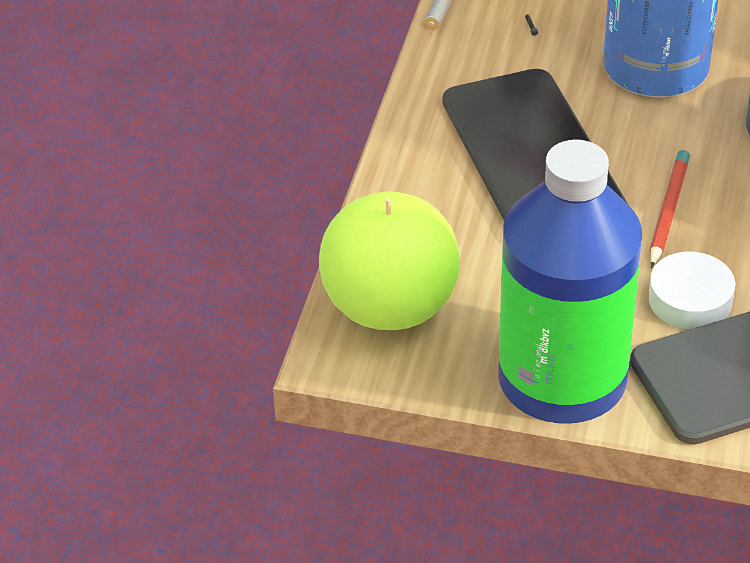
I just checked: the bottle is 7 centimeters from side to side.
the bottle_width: 7 centimeters.
